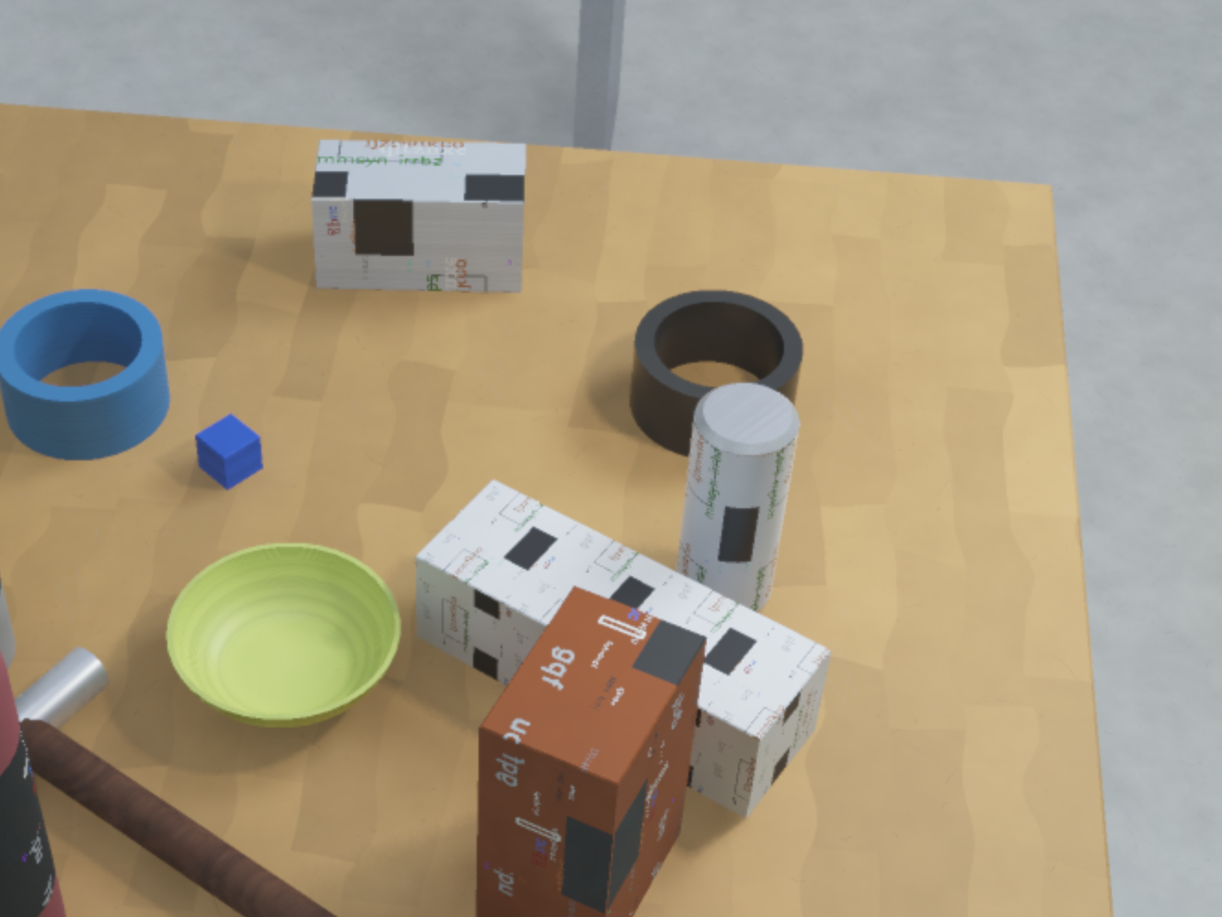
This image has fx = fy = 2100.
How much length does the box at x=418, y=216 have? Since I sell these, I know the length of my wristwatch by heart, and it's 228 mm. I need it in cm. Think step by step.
Distance from the camera ≈ 130.1 cm
Edge pixels: (313, 213), (523, 218)
Span in pixels = sqrt((523 - 313)^2 + (218 - 213)^2) = 210 px
Actual span = distance from the camera * span in pixels / focal length = 130.1 * 210 / 2100 = 13.0 cm
